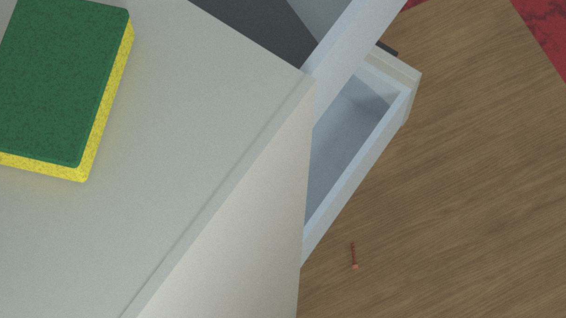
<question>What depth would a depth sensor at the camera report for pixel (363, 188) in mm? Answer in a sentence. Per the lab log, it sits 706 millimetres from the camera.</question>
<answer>I'll go with the given 706 millimetres.</answer>
